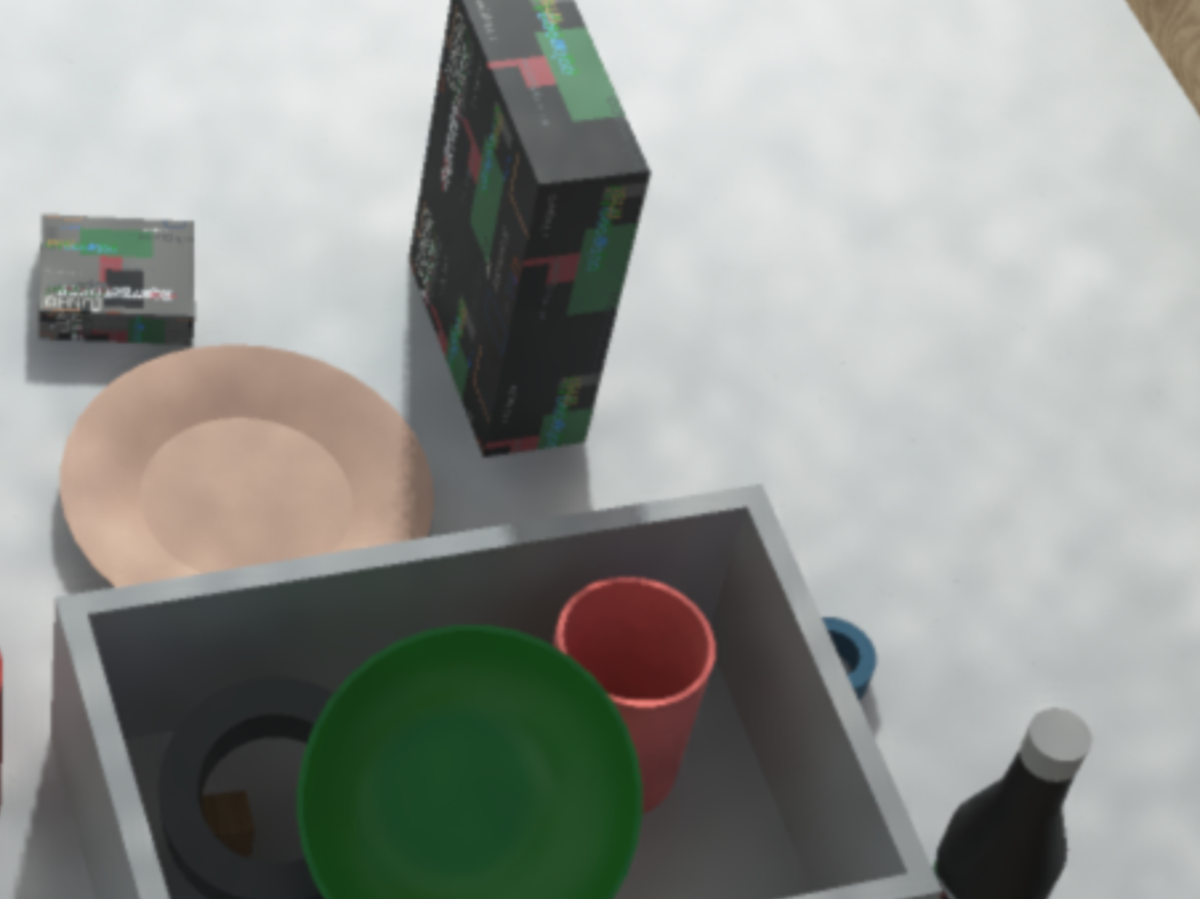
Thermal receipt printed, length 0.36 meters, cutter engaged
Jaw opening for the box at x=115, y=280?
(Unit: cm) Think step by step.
Depth: about 180.9 cm
Endpoints: (41, 276), (192, 282)
Size in pixels = sqrt((192 - 41)^2 + (282 - 276)^2) = 151 px
Focal length: about 3140 px
True size = depth * size in pixels / focal length = 180.9 * 151 / 3140 = 8.7 cm
